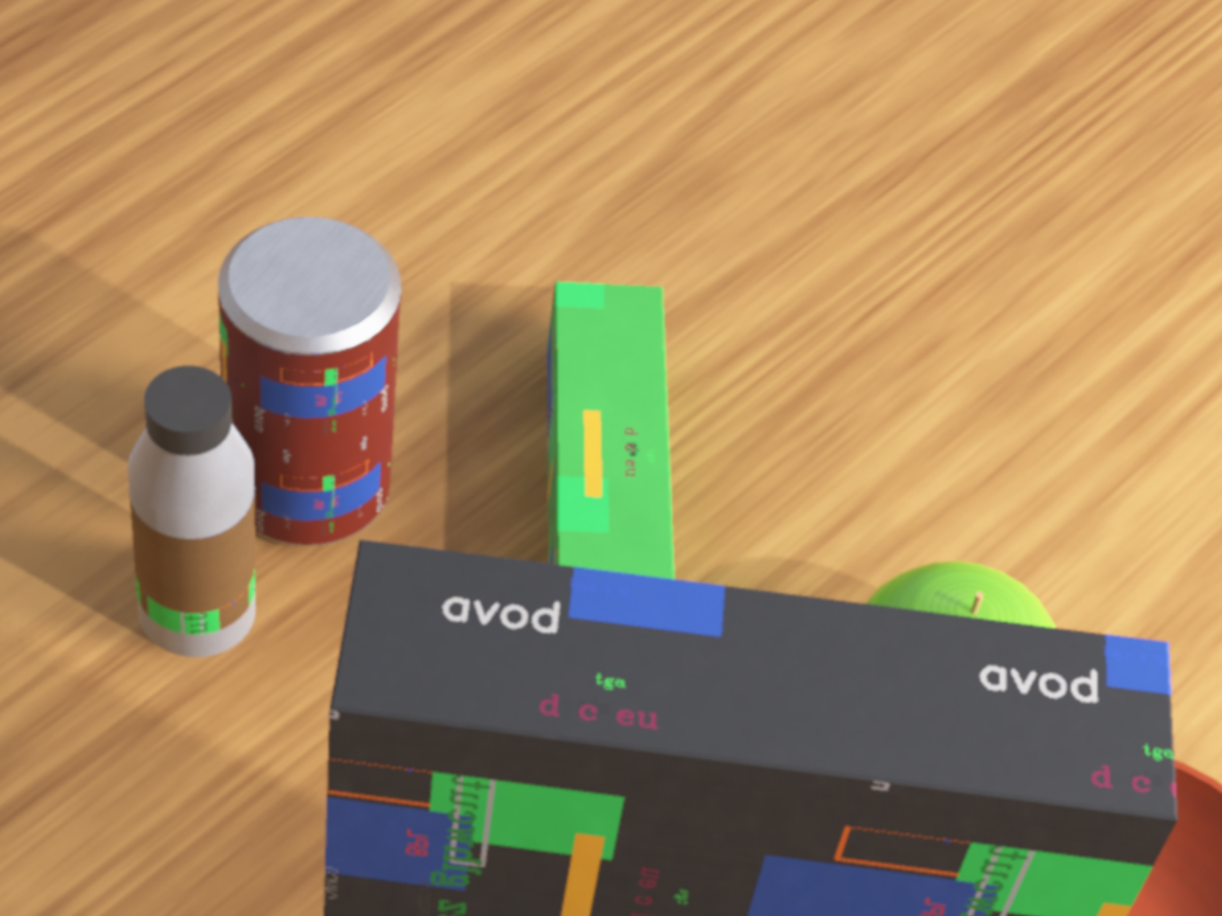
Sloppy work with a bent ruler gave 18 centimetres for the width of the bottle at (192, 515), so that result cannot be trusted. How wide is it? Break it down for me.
Depth ≈ 93.8 cm
Edge pixels: (131, 513), (253, 508)
Size in the image = √((253 − 131)² + (513 − 508)²) = 122 px
Focal length ≈ 2640 px
True size = depth × size in the image ÷ focal length = 93.8 × 122 ÷ 2640 = 4.3 cm
